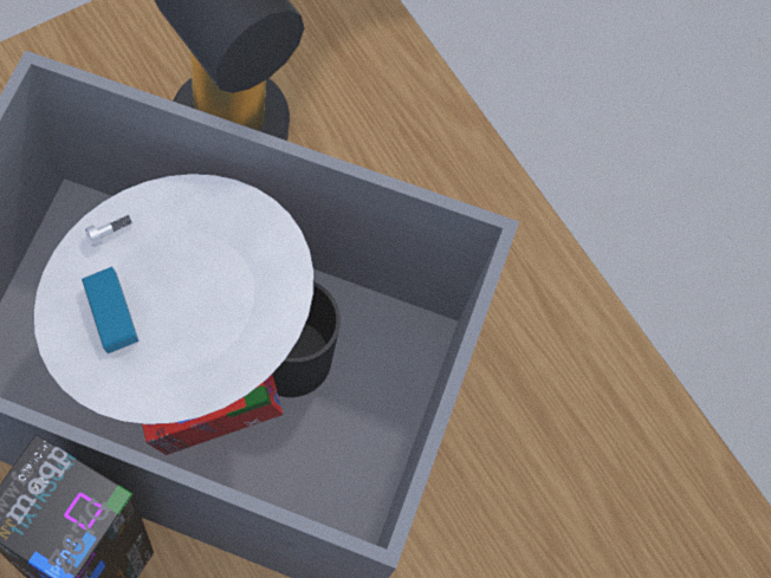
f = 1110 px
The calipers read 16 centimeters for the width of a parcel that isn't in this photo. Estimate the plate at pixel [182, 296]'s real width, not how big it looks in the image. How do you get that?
Depth ≈ 78.9 cm
Opposite edges: (39, 350), (308, 247)
Size in the image = √((308 - 39)² + (350 - 247)²) = 288 px
Actual size = depth × size in the image / focal length = 78.9 × 288 / 1110 = 20.5 cm
